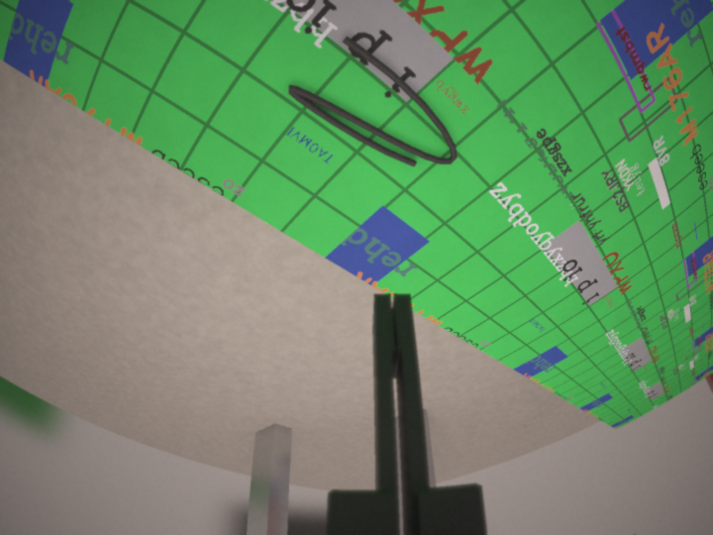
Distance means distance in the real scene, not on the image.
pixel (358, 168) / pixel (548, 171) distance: 0.17 m.
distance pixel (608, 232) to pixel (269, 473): 2.72 m.
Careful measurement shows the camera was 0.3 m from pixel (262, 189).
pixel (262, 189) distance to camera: 0.3 m.
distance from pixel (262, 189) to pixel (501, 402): 2.76 m.
